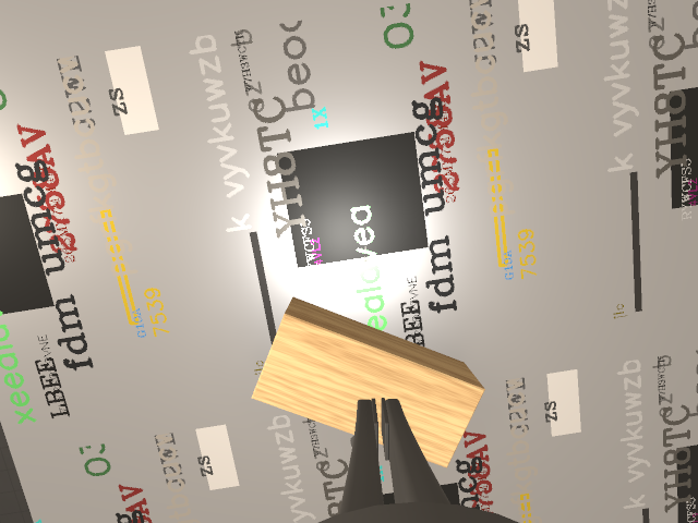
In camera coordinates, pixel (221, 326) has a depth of 7.4 inches.
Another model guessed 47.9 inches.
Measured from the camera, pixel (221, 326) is 7.4 inches away.
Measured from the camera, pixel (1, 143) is 6.8 inches away.
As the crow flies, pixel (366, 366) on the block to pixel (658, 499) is 7.6 inches.
